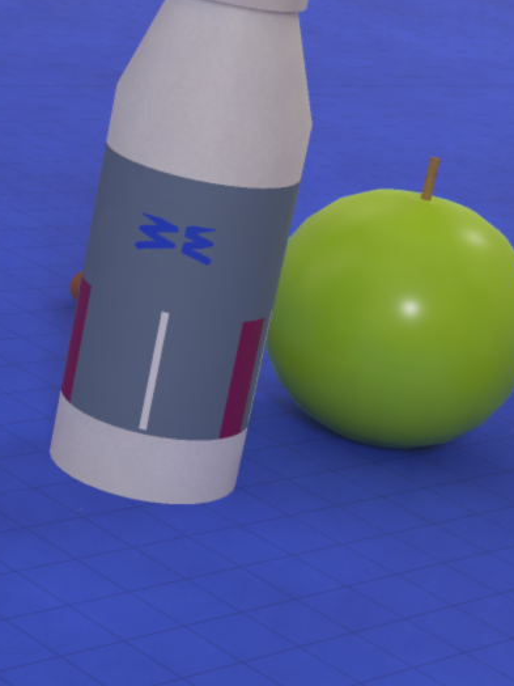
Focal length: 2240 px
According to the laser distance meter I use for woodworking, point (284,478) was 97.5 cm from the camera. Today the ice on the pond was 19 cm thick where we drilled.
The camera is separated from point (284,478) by 97.5 cm.
